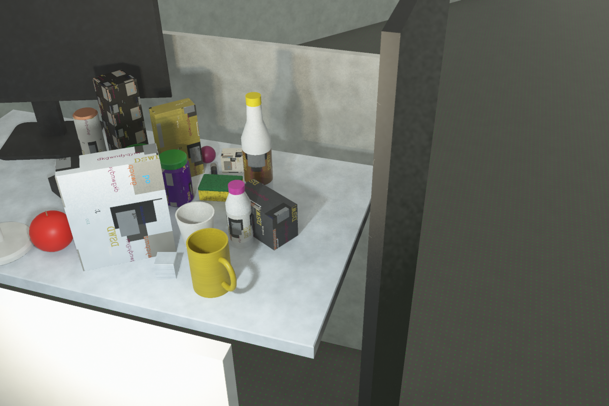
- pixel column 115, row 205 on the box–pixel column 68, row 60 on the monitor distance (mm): 497
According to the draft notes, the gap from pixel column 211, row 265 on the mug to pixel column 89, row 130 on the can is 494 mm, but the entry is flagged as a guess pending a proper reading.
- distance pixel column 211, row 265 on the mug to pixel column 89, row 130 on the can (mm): 517
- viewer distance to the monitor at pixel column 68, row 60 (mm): 1394
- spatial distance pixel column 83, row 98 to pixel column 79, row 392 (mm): 946
